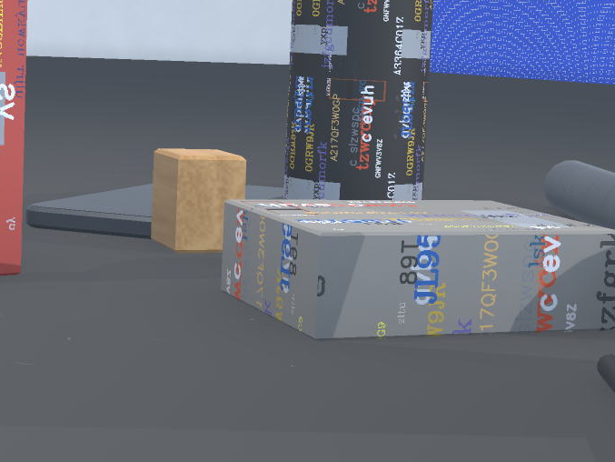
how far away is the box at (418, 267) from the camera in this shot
38.9 cm
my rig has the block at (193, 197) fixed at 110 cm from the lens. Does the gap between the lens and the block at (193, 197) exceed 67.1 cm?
Yep
